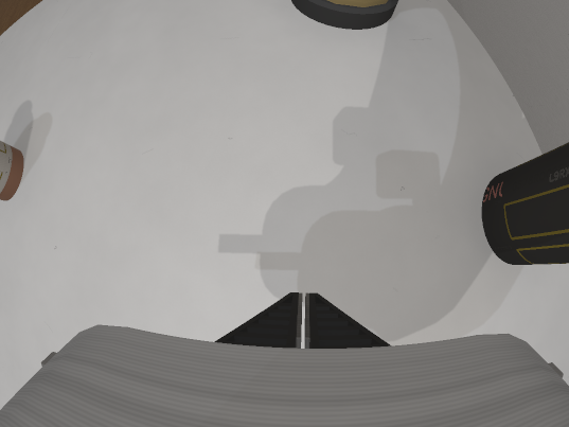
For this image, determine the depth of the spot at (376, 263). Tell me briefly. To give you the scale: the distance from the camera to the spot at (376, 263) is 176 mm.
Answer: The depth of the spot at (376, 263) is 176 mm.
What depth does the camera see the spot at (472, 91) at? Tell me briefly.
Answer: The range from the camera to the spot at (472, 91) is 197 mm.
